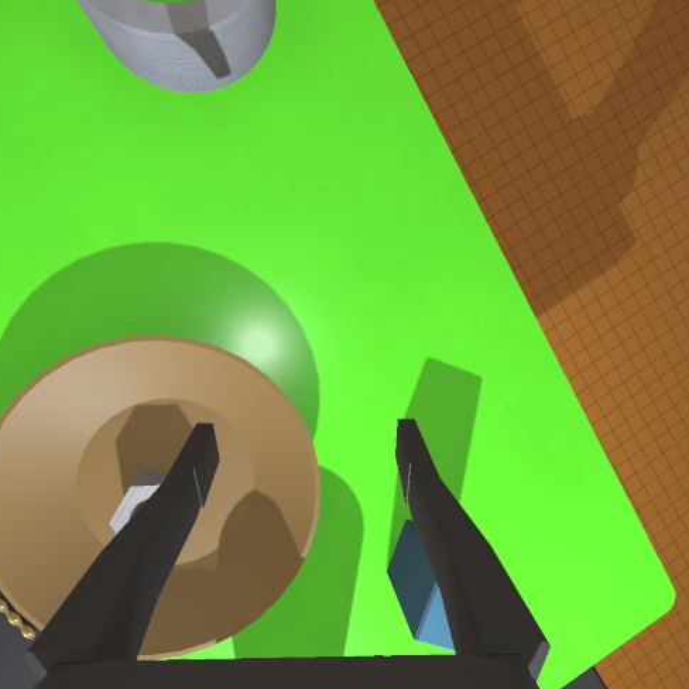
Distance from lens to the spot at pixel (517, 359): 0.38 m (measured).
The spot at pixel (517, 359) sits 0.38 m from the camera.
